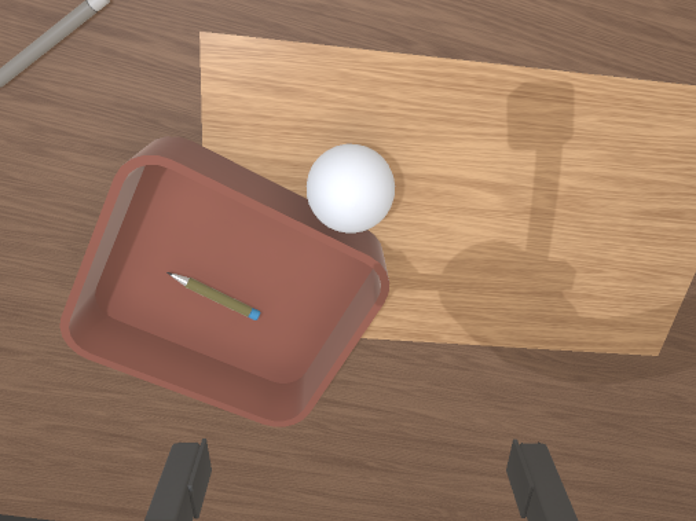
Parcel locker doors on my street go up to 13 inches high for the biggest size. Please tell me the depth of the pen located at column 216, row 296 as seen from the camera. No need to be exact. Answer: 18 inches
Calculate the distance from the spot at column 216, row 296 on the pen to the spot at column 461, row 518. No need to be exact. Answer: 16 inches
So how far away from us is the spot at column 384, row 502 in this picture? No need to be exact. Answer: 24 inches
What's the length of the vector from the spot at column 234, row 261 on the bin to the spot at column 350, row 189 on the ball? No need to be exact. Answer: 6 inches
